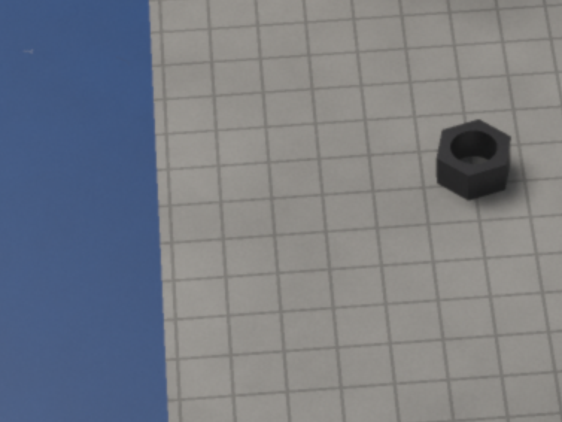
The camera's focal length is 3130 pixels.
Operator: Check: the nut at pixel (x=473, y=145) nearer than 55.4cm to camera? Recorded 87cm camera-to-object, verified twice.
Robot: no
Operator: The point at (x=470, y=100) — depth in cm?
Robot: about 88.9cm
